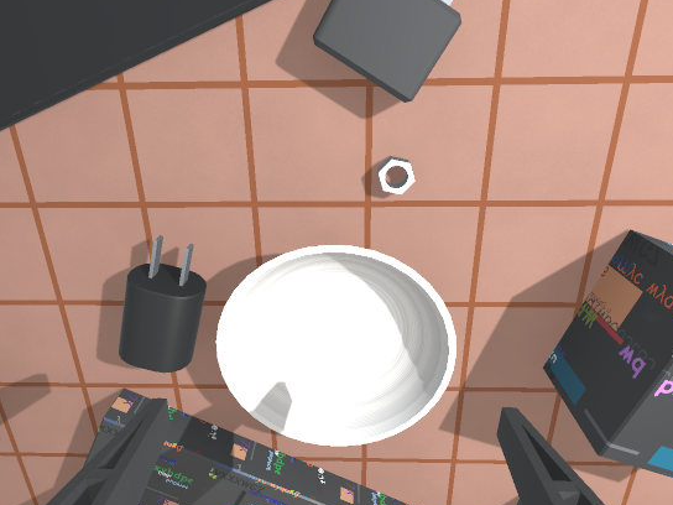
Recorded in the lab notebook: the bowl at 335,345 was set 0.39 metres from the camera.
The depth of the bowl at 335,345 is 0.39 metres.
